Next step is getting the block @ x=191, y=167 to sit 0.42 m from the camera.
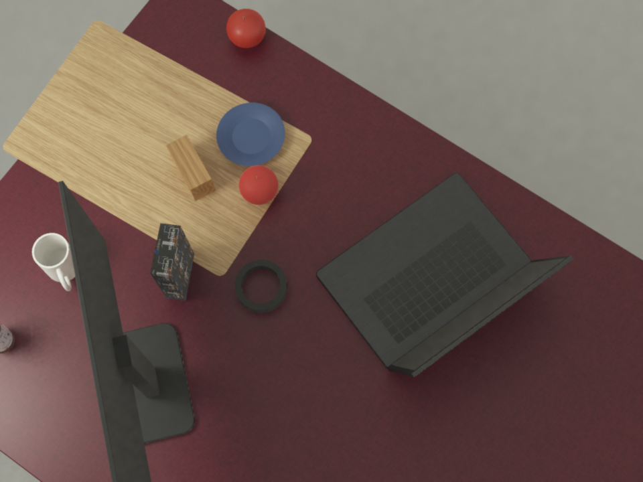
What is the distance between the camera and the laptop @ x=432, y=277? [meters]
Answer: 2.26 m
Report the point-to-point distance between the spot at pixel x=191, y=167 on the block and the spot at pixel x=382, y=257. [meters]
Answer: 0.41 m
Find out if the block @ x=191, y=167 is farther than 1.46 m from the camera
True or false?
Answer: true
